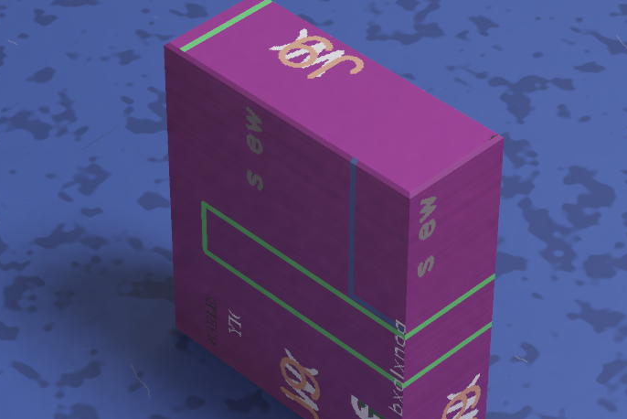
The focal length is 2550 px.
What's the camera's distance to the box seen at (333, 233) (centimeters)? about 51.8 cm
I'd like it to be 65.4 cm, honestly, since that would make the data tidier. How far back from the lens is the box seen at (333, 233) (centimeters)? about 51.8 cm
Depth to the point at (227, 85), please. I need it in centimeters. about 52.1 cm
